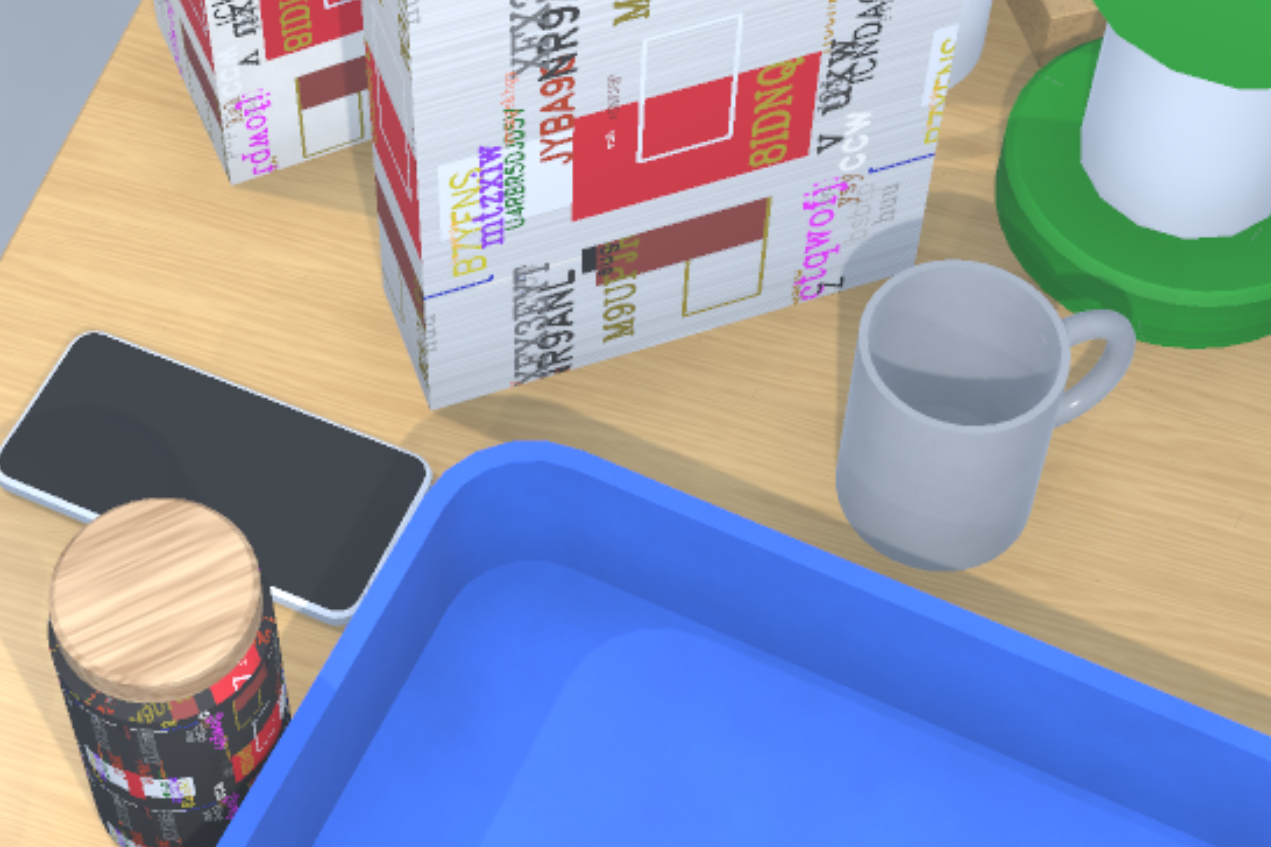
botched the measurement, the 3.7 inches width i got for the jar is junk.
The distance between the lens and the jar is 30.2 inches.
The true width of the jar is 2.5 inches.
